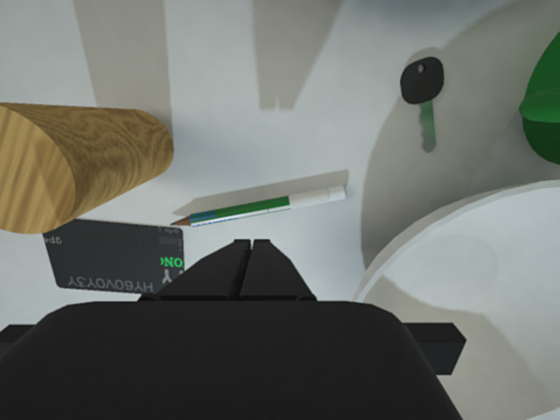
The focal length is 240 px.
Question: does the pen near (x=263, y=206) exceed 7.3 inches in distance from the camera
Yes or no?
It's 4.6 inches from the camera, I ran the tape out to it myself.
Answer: no

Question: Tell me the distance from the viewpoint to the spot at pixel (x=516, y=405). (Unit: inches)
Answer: 5.1

